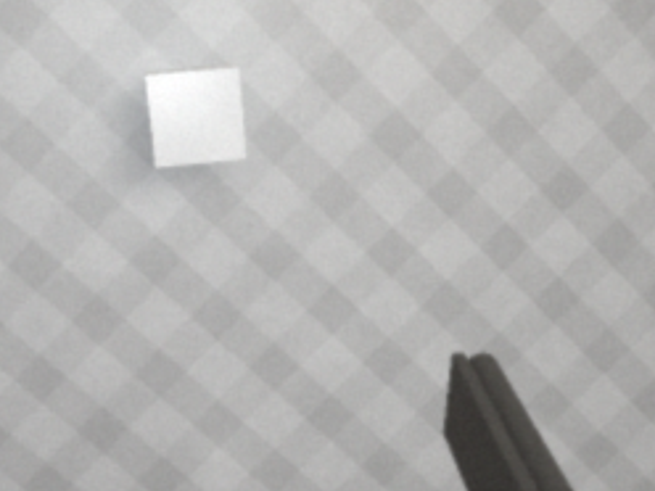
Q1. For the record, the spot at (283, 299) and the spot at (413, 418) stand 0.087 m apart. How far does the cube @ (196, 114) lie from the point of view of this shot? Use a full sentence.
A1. The camera is separated from the cube @ (196, 114) by 0.285 m.

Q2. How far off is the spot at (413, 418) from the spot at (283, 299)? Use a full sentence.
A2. The spot at (283, 299) and the spot at (413, 418) are 0.087 m apart.

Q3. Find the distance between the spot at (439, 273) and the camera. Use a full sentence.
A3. The spot at (439, 273) is at a depth of 0.365 m.

